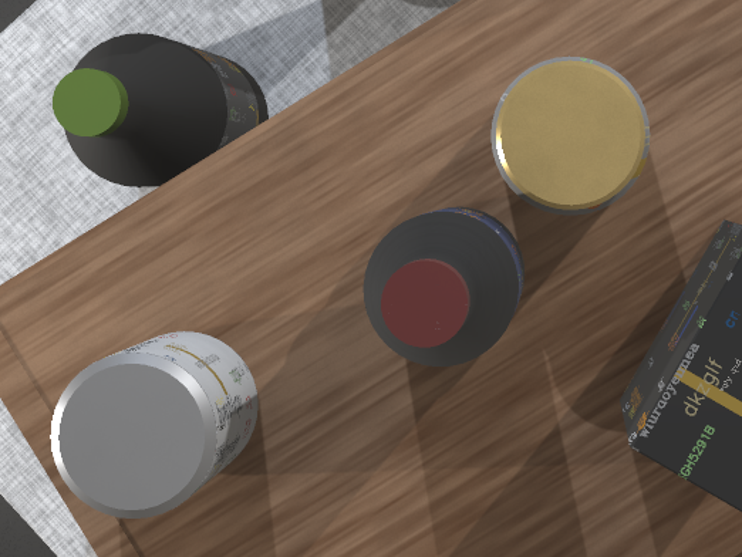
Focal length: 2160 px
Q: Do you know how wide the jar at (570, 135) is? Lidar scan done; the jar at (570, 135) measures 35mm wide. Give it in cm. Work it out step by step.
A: Real size = 3.5 cm, as given
Answer: 3.5 cm
